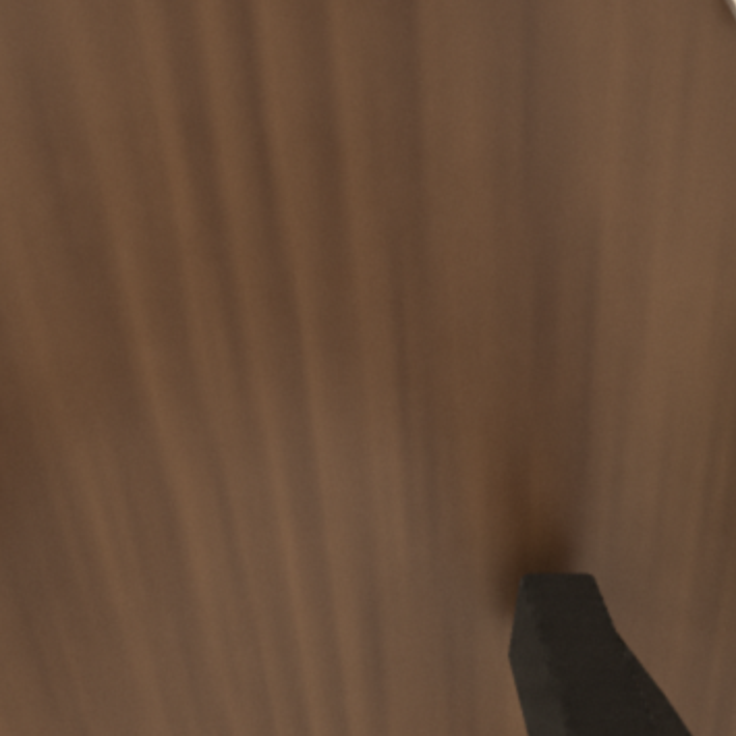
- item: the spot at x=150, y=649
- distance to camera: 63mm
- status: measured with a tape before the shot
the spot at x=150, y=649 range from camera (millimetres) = 63
